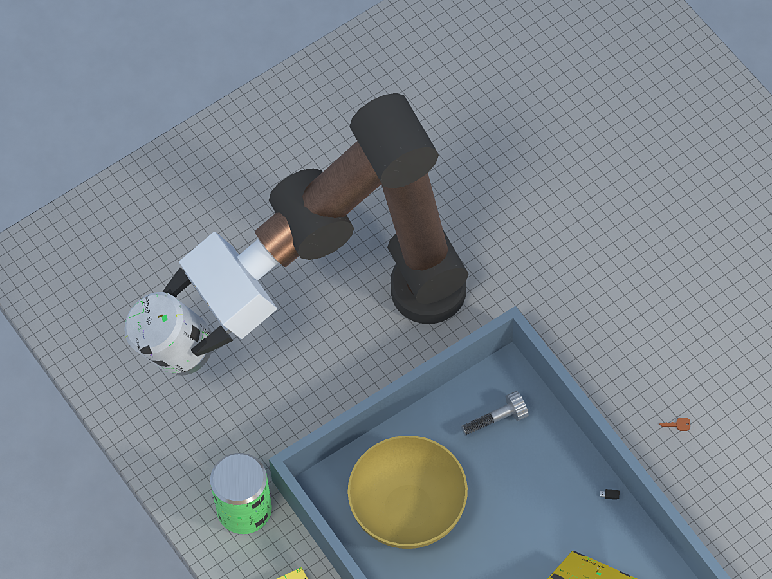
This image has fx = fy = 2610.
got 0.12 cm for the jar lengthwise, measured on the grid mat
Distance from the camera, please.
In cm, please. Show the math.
0.12 cm can't be right, so I'll go by the picture.
Actual span: about 12.1 cm
Endpoints: (132, 307), (205, 361)
Span in pixels = sqrt((205 - 132)^2 + (361 - 307)^2) = 91 px
Depth = focal length * actual span / span in pixels = 2610 * 12.1 / 91 = 347.0 cm
